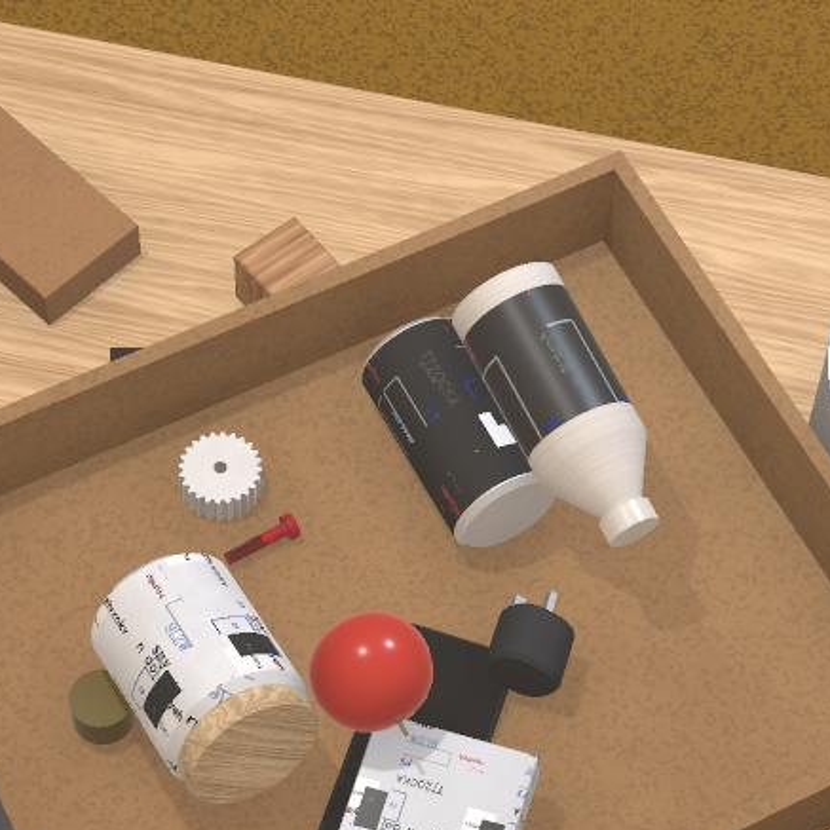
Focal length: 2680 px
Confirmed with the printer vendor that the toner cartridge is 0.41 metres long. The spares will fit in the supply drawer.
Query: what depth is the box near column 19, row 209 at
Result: 1.59 metres.
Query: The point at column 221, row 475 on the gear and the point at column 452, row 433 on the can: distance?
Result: 0.14 metres.
